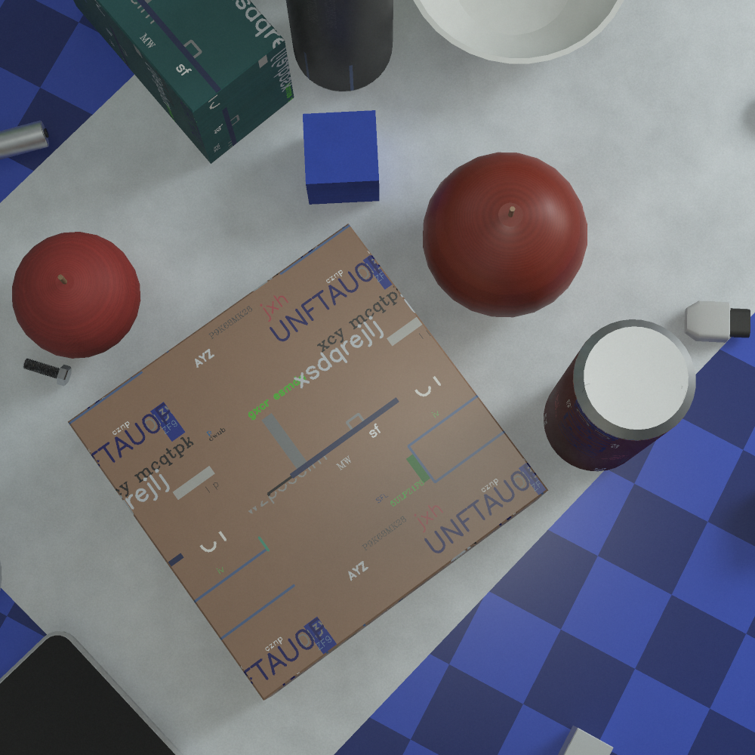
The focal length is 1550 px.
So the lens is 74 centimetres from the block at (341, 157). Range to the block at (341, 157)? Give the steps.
Depth = 74.0 cm (your figure)
No estimate is needed, so the answer is 74.0 cm.
